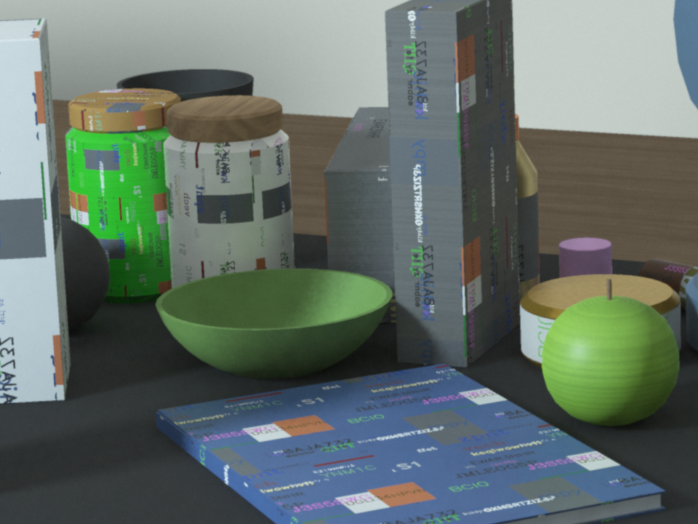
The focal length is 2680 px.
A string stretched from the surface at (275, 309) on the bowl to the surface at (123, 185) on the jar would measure 5 inches.
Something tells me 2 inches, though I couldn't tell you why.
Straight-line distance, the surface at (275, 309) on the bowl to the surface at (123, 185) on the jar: 5 inches.
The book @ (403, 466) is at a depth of 49 inches.
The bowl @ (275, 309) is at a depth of 59 inches.
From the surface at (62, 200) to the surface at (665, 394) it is 180 inches.
